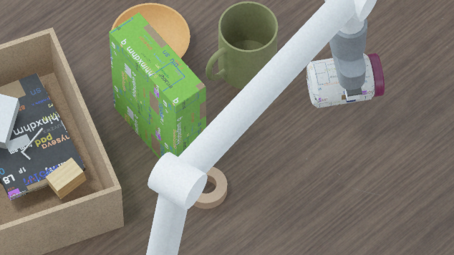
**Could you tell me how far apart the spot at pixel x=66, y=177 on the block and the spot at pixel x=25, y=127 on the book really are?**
0.12 meters.

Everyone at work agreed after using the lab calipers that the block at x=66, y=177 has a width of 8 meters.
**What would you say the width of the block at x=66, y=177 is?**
About 0.05 meters, going by the photo. Is 8 meters a typo?

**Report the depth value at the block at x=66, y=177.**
3.65 meters.

